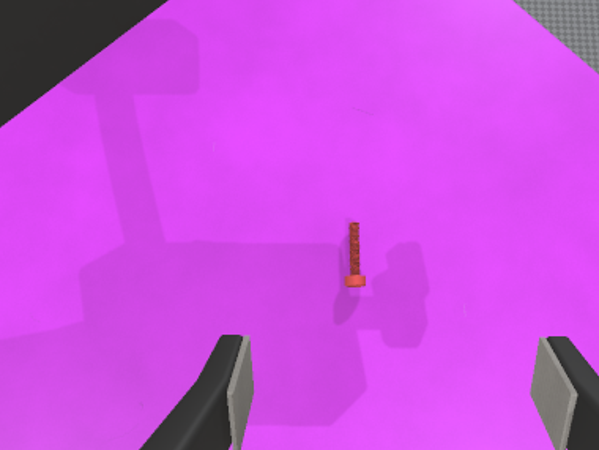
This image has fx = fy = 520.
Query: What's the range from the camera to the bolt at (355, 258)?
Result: ~234 mm
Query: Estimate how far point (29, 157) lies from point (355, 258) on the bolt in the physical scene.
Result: ~168 mm
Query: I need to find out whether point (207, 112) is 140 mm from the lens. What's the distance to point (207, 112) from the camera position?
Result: ~264 mm
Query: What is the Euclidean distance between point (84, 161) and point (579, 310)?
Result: ~243 mm
